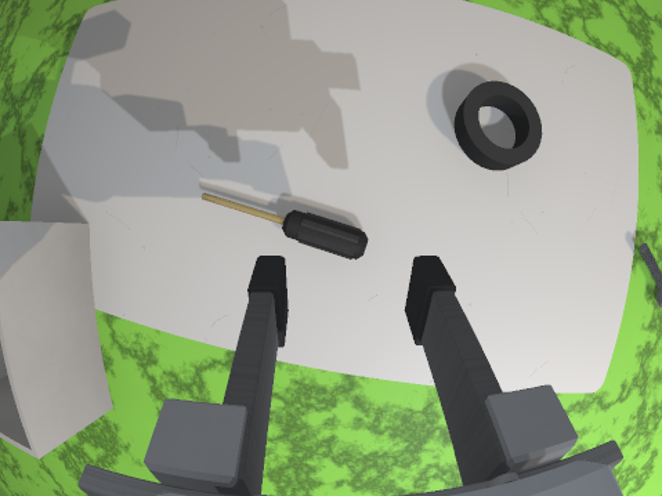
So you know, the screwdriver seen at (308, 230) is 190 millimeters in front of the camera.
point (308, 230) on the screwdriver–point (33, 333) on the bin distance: 195 millimeters
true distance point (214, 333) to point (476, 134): 208 millimeters
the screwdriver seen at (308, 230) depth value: 190 millimeters
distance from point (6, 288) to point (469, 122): 296 millimeters
